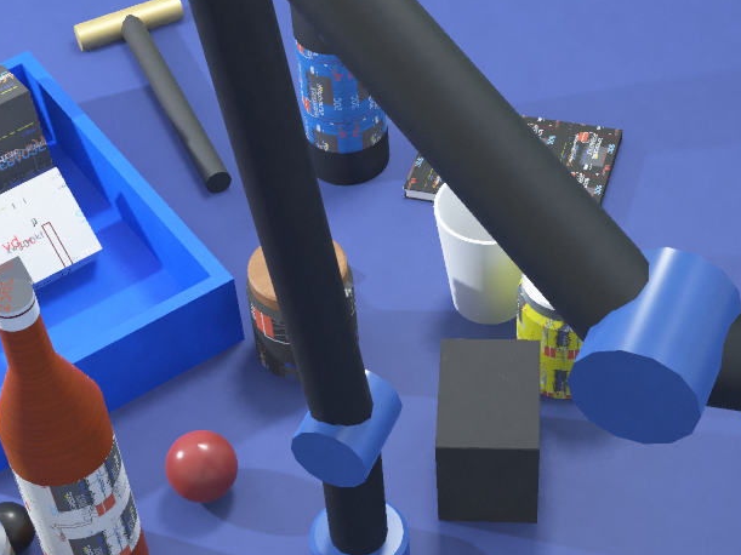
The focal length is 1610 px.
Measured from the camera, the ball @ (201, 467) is 1.23 m away.
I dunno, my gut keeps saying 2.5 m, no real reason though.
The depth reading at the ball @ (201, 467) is 1.23 m.
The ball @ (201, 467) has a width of 0.05 m.
